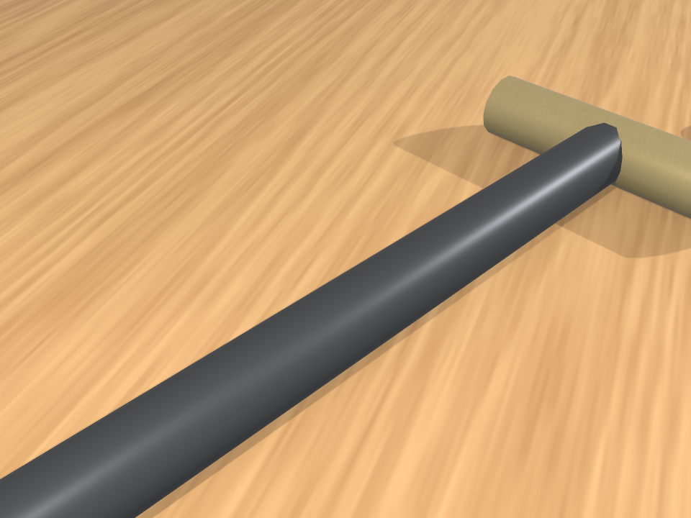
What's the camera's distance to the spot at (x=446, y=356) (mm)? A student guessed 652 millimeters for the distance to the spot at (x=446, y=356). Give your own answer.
224 millimeters.
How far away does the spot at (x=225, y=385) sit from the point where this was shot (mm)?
183 millimeters.
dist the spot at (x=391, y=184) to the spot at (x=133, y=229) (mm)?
105 millimeters.
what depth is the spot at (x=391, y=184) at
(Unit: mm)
302 millimeters.
